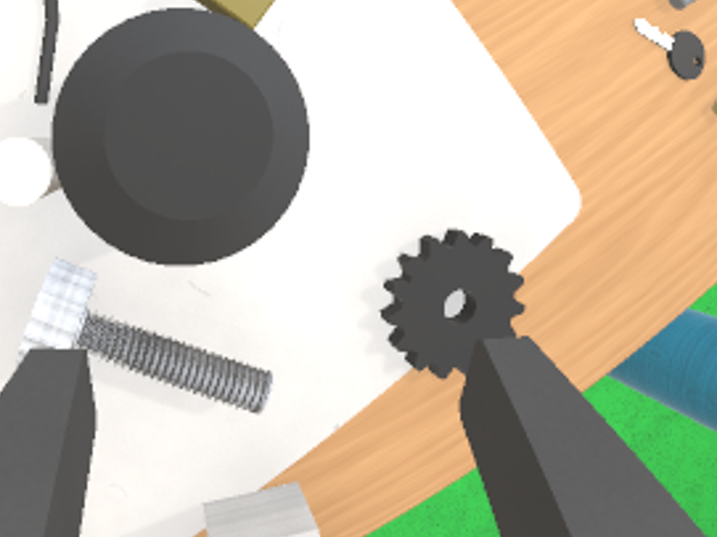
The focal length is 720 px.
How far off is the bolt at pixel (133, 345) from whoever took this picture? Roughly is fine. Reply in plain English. The distance between the lens and the bolt at pixel (133, 345) is 22 cm.
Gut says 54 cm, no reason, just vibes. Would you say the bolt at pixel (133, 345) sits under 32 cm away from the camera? Yep
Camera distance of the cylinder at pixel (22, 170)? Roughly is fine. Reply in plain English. The distance from the camera to the cylinder at pixel (22, 170) is 17 cm.
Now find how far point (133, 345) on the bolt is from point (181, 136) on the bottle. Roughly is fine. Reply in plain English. The distance from point (181, 136) on the bottle to point (133, 345) on the bolt is 12 cm.
